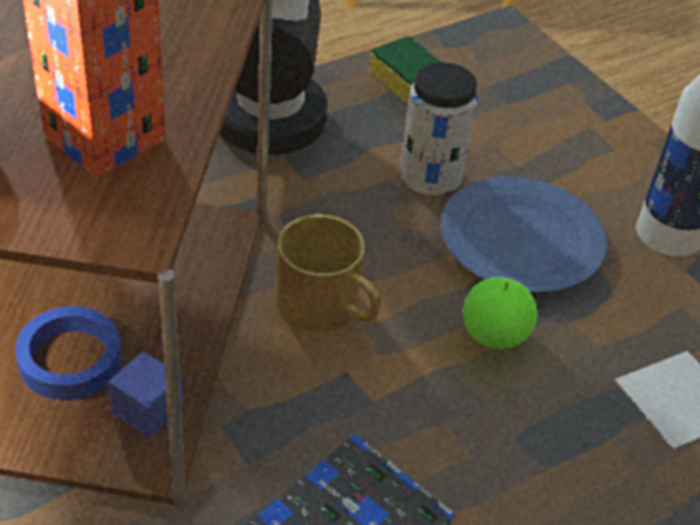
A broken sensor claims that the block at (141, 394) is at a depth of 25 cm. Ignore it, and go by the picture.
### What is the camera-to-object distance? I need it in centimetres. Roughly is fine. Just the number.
105

